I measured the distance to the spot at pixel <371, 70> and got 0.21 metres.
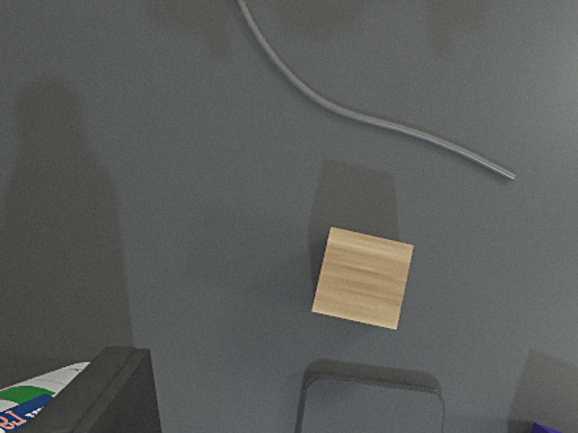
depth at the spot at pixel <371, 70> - 0.21 metres.
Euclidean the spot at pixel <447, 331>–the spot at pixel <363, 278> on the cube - 0.056 metres.
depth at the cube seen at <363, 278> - 0.167 metres.
